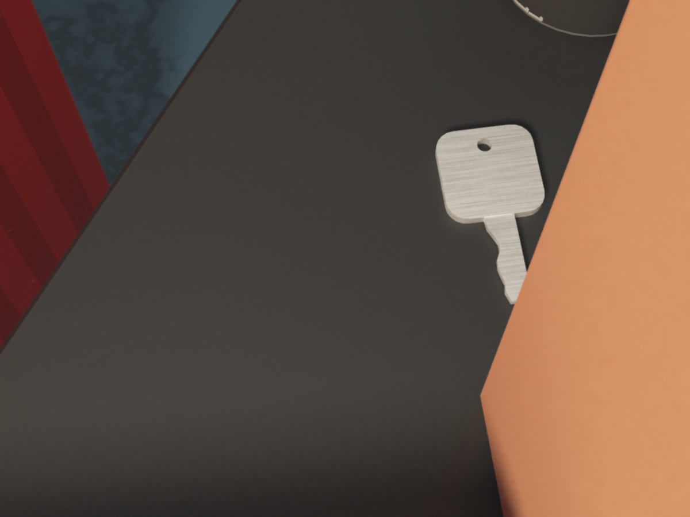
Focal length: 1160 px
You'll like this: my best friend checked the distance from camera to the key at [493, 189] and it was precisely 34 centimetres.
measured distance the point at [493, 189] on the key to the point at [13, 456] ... 15 centimetres
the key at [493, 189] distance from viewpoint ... 34 centimetres
